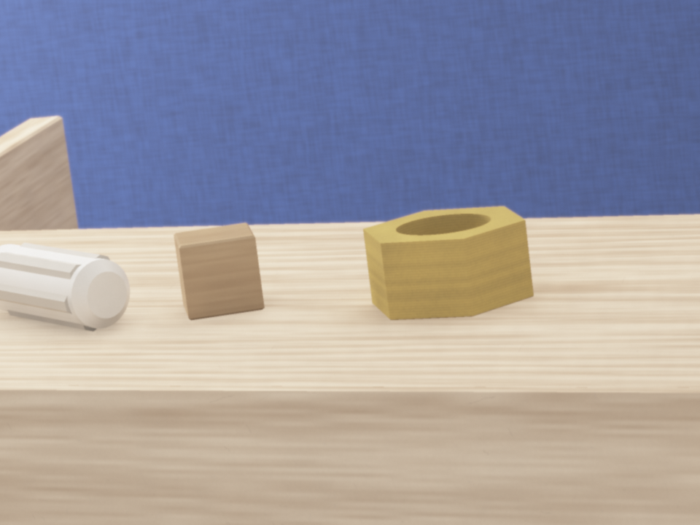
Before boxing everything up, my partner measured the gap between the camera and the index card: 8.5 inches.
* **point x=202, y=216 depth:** 61 inches
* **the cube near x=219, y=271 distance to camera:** 31.1 inches
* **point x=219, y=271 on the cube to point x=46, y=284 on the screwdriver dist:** 1.8 inches
